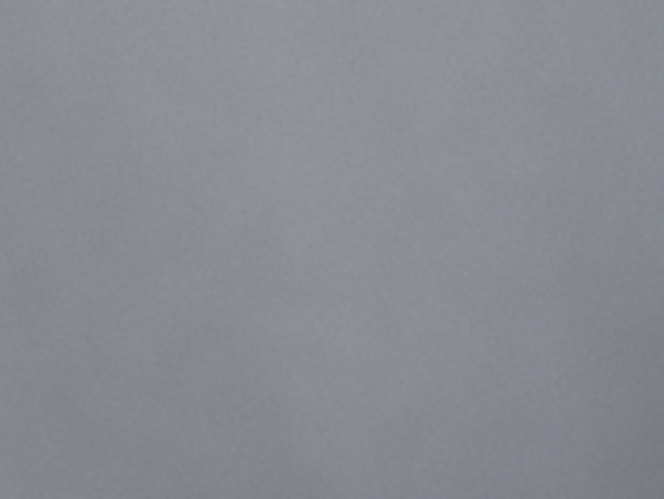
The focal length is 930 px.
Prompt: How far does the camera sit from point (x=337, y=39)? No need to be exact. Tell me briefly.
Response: The depth at point (x=337, y=39) is 10 in.

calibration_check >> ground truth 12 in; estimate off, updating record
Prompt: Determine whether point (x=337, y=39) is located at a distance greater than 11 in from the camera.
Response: Yes.

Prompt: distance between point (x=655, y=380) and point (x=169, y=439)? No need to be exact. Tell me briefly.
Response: Point (x=655, y=380) and point (x=169, y=439) are 5 in apart.

